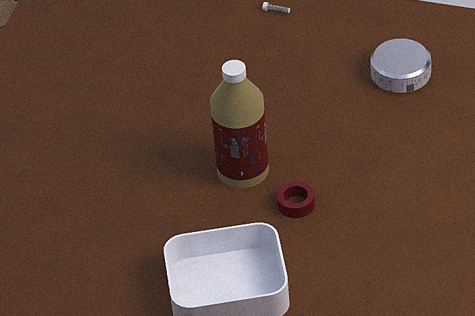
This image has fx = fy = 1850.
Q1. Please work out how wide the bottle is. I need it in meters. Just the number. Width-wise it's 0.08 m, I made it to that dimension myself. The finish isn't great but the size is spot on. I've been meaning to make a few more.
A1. 0.08

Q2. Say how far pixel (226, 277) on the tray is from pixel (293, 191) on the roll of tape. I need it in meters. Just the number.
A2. 0.19

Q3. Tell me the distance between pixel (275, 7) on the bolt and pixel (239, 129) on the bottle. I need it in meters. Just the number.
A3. 0.44

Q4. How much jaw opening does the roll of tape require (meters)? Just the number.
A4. 0.06

